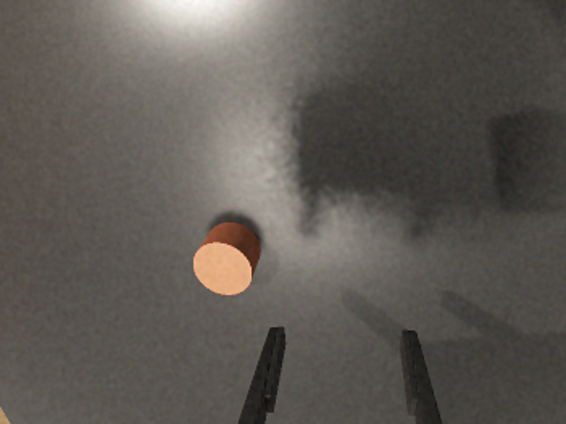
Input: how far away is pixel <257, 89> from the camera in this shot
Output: 6 inches
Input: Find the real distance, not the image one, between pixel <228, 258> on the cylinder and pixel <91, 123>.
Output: 4 inches
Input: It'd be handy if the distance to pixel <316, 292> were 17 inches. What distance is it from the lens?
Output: 8 inches
